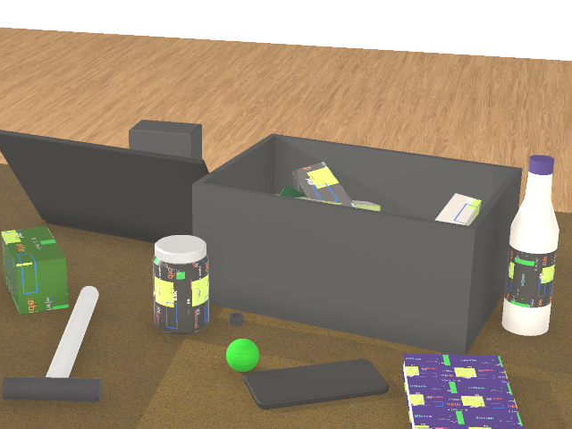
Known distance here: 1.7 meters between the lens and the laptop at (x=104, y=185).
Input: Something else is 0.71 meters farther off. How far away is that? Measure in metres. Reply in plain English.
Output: That comes to 2.41 meters.
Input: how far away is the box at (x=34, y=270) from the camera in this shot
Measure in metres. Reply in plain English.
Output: That's 1.52 meters.
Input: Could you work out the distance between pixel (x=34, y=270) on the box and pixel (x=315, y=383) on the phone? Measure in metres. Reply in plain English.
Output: I get 0.43 meters.
